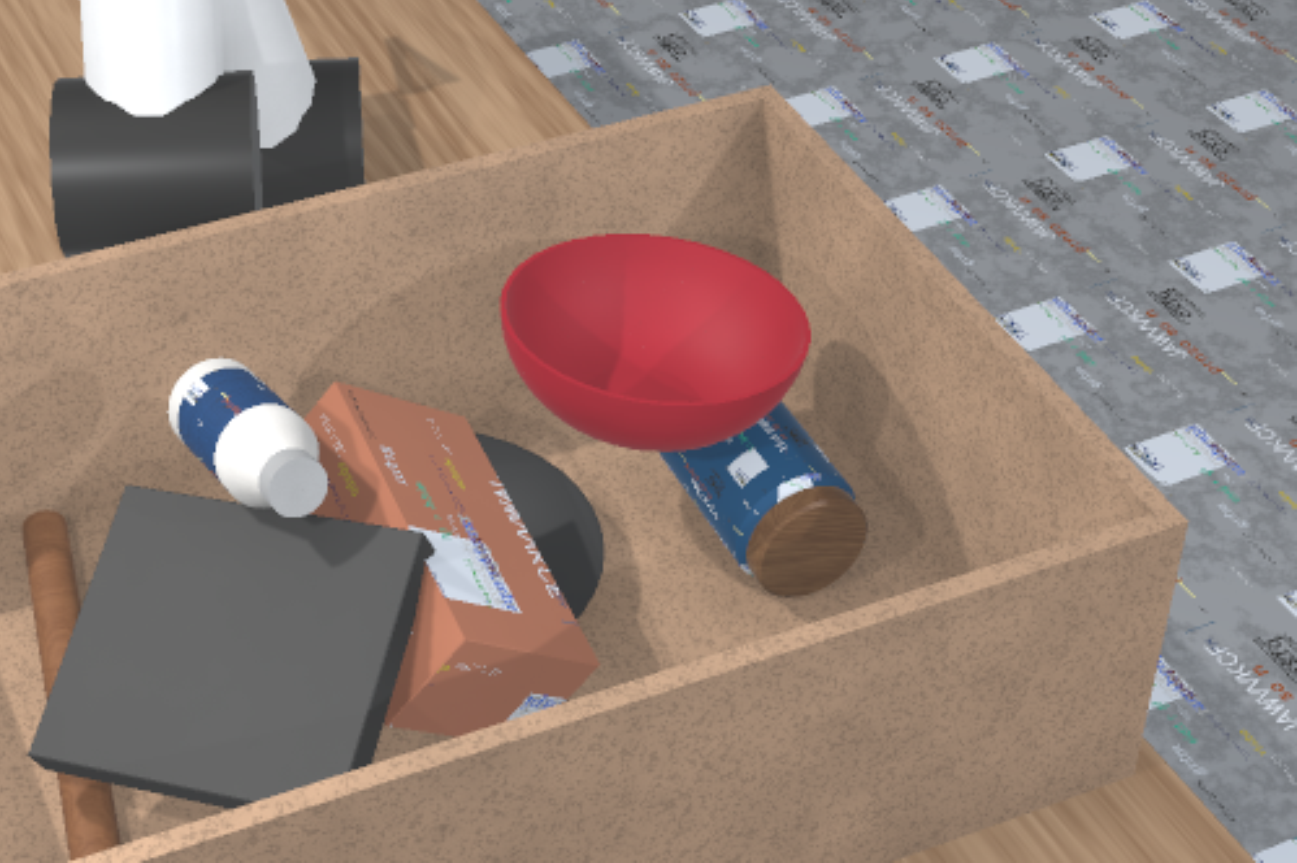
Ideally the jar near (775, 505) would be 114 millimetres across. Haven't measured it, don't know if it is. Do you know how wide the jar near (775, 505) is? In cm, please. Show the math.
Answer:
Distance from the camera ≈ 130.1 cm
Opposite edges: (721, 536), (827, 460)
Span in pixels = √((827 - 721)² + (536 - 460)²) = 130 px
Focal length ≈ 2470 px
Actual span = distance from the camera · span in pixels / focal length = 130.1 · 130 / 2470 = 6.8 cm
